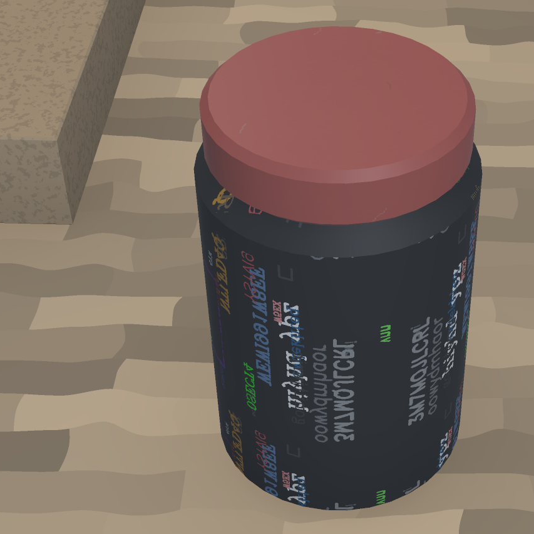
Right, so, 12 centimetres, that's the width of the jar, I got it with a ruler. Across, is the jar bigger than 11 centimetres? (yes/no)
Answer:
Yes
